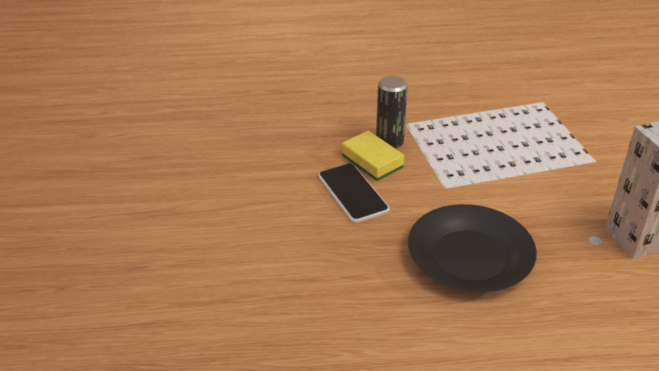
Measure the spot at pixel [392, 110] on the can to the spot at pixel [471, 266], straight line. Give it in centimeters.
Straight line: 33.9cm.
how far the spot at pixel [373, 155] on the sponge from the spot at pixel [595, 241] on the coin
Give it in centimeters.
It's about 40.4cm.
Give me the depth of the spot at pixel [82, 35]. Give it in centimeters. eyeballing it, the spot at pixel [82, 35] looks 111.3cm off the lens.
178.4cm, roughly.
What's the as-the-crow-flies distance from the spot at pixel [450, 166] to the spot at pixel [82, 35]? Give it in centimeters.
Somewhere around 96.2cm.
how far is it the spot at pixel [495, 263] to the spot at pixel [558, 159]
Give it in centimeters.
approx 31.9cm
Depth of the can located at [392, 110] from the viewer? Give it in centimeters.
Around 135.5cm.
